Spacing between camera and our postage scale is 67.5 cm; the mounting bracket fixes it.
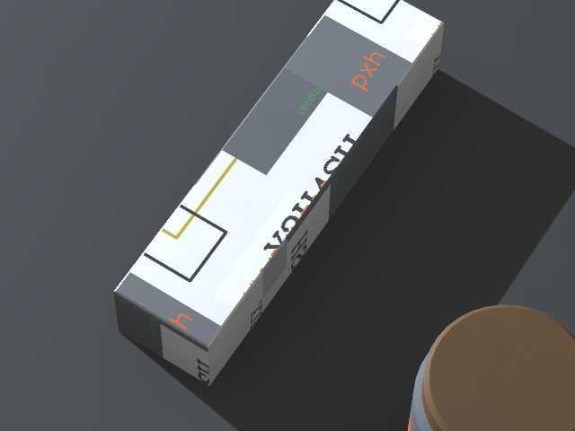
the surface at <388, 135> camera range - 104.9 cm
